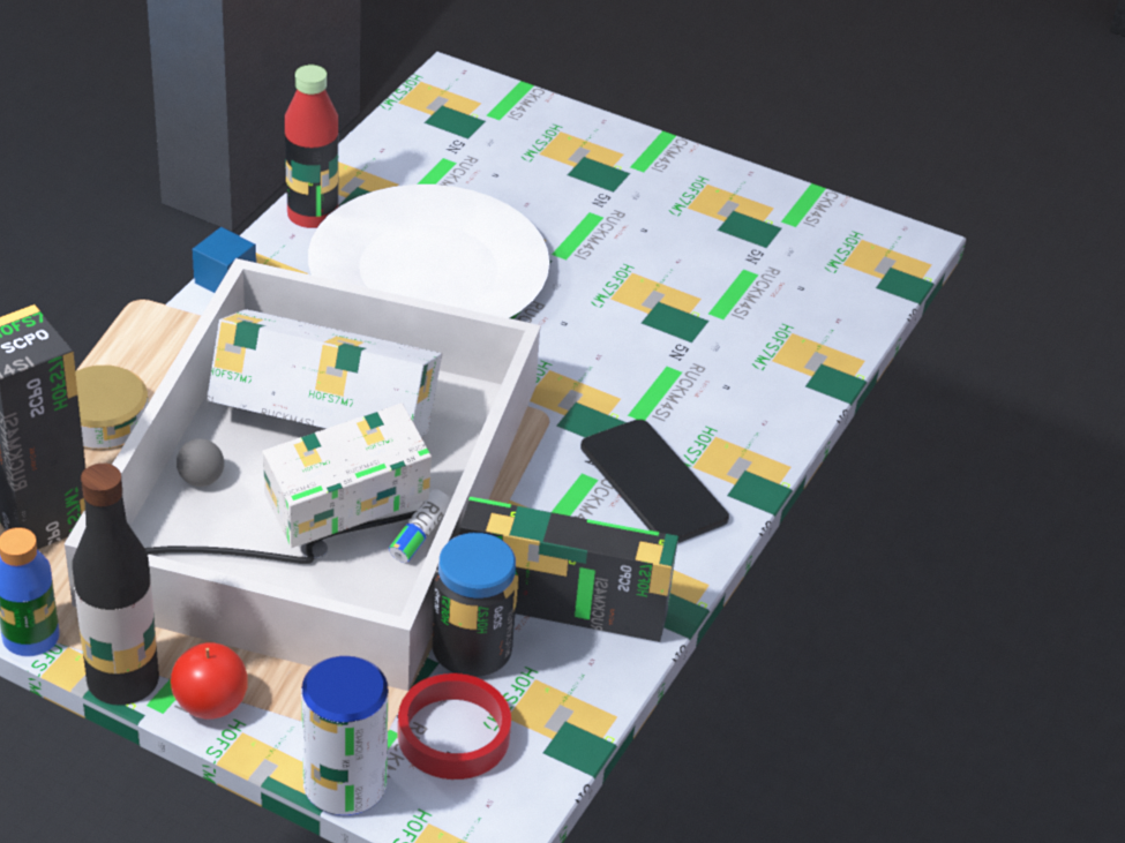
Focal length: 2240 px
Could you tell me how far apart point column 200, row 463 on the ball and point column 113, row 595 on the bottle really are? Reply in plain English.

0.27 metres or so.

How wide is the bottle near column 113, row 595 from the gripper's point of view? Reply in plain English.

0.06 metres or so.

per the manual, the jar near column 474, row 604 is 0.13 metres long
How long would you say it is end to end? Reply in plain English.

It's 0.13 metres long.

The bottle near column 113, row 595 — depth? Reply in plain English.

It's 1.88 metres away.

